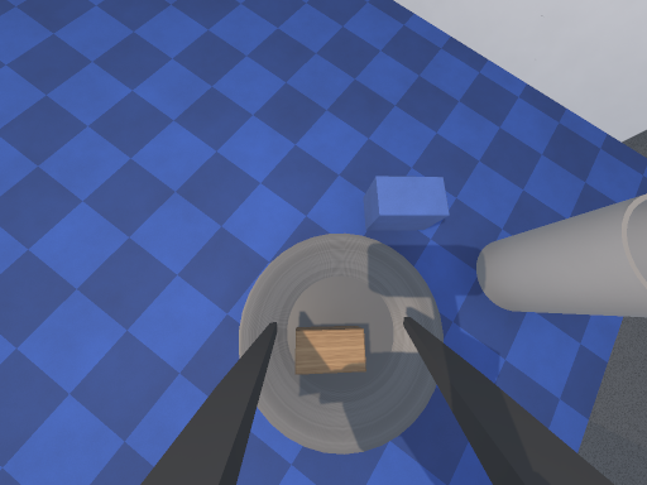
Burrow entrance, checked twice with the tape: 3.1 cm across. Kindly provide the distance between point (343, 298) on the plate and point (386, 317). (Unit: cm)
4.1
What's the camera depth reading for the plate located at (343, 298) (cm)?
21
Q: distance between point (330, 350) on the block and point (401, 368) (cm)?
6.6
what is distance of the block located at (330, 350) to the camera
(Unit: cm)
17.4
